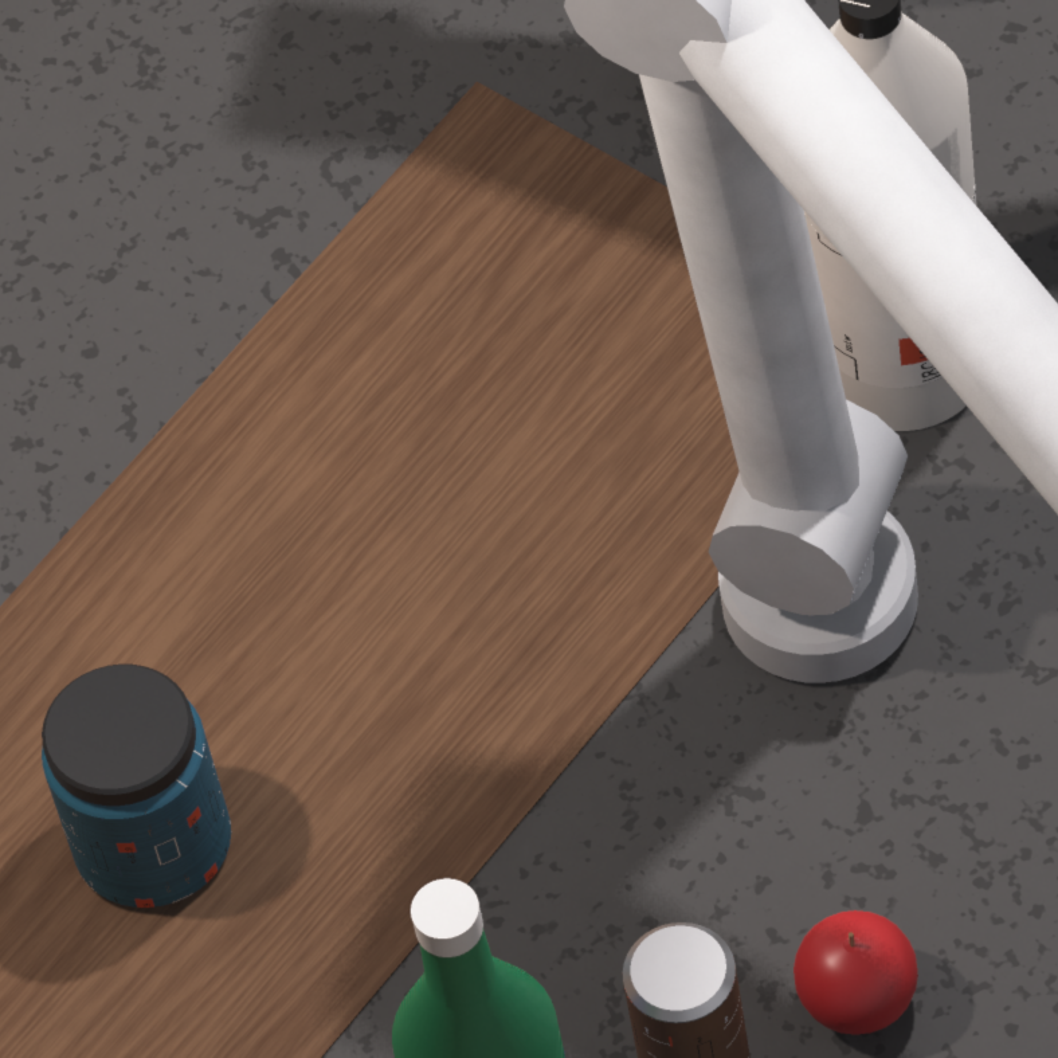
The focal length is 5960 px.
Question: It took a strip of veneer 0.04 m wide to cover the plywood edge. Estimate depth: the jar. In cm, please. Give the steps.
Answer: True span ≈ 7.8 cm
Edges: (58, 811), (211, 760)
Span in the image = √((211 − 58)² + (811 − 760)²) = 161 px
Depth = focal length × true span / span in the image = 5960 × 7.8 / 161 = 288.7 cm
